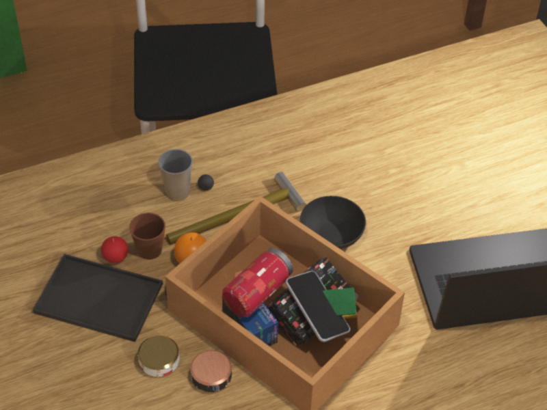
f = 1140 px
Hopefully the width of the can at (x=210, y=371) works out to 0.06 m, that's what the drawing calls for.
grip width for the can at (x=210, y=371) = 0.08 m
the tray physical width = 0.24 m
